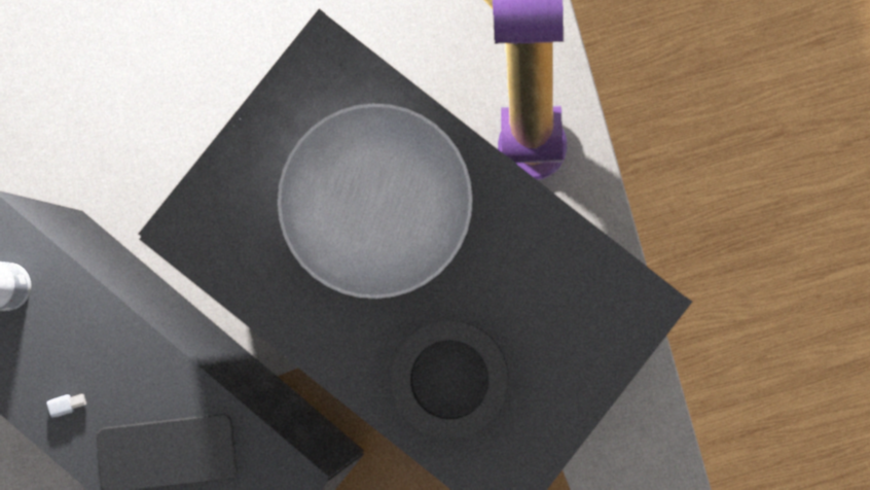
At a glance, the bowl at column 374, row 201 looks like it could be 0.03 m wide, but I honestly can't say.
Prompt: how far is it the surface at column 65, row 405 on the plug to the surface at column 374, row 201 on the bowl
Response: The distance is about 0.46 m.

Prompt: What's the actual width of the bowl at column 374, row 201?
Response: 0.19 m wide.

